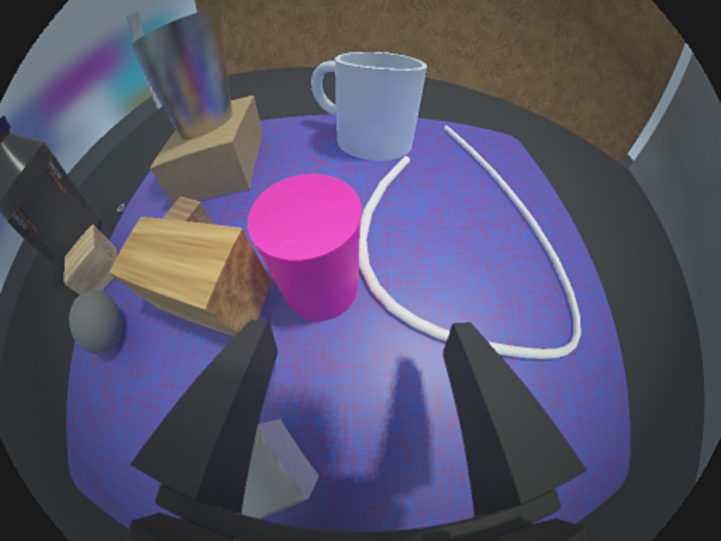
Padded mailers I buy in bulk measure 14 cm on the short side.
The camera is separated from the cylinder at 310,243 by 7.2 cm.
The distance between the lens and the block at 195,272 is 7.9 cm.
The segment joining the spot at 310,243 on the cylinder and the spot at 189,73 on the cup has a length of 14.2 cm.
